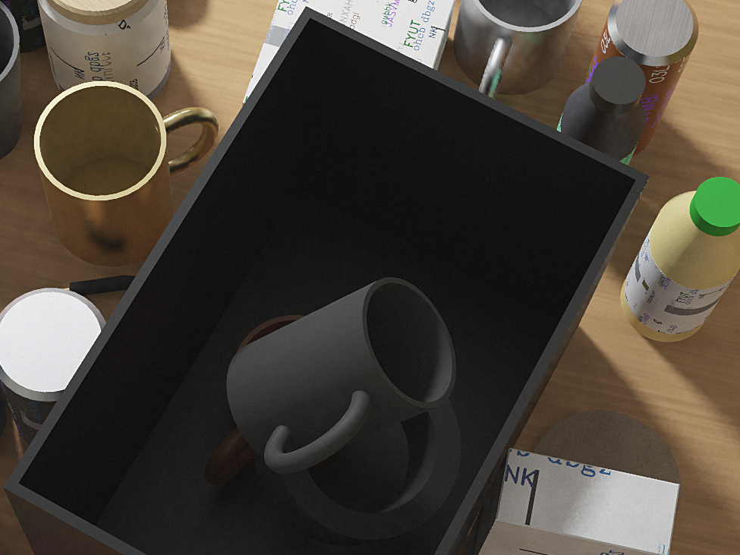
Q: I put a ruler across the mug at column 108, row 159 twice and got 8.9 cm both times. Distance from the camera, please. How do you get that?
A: Real span = 8.9 cm (from the question)
Edges: (37, 123), (172, 200)
Span in pixels = √((172 - 37)² + (200 - 123)²) = 155 px
Focal length ≈ 1880 px
Depth = focal length · real span / span in pixels = 1880 · 8.9 / 155 = 107.9 cm
